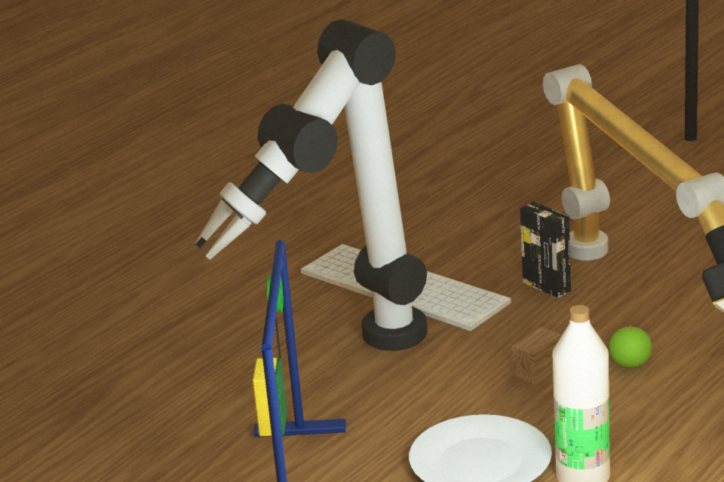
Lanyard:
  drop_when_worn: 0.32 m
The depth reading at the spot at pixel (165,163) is 4.15 m.
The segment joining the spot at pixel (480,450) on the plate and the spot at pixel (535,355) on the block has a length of 0.24 m.
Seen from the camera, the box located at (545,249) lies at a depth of 3.4 m.
